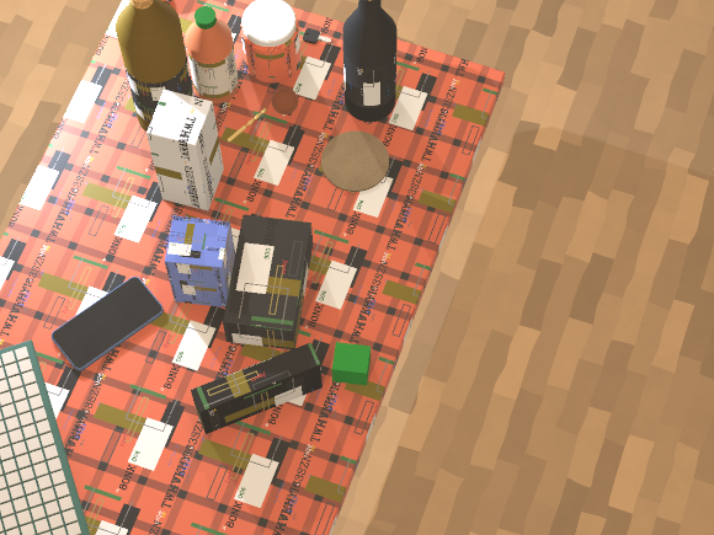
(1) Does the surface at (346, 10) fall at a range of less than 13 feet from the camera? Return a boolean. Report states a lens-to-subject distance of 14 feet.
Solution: false
